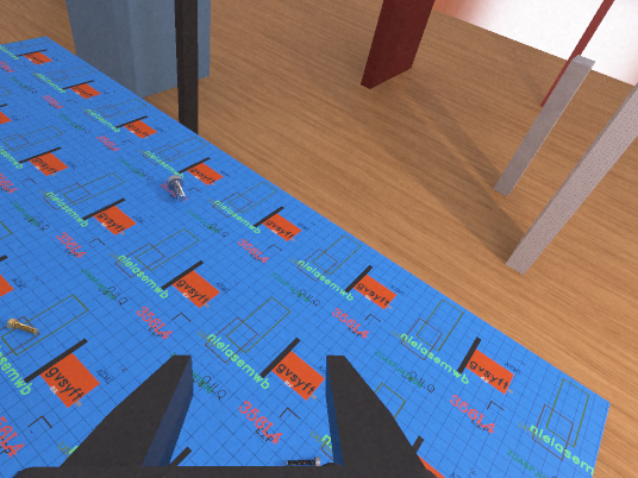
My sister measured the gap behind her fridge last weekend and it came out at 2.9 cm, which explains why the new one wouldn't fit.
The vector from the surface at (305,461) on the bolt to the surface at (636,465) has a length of 137.3 cm.
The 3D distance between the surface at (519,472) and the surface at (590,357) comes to 136.1 cm.
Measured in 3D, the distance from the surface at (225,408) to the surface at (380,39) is 255.8 cm.
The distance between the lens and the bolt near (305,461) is 38.4 cm.
